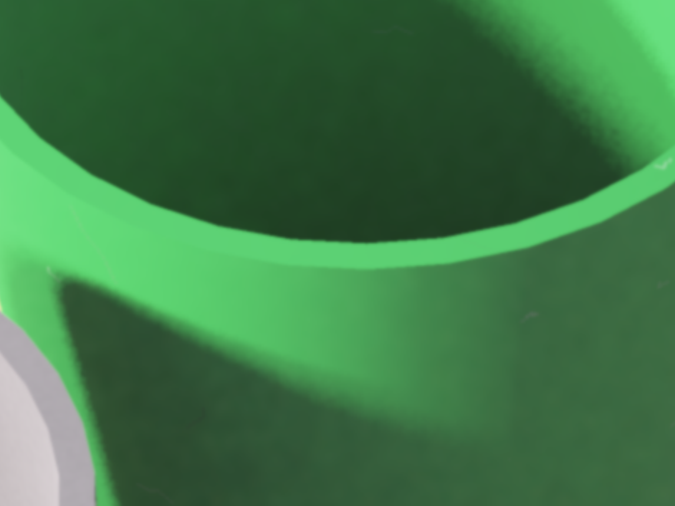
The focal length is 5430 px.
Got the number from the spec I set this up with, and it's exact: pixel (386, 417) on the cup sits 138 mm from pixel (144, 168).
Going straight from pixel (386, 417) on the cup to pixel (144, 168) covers 138 mm.
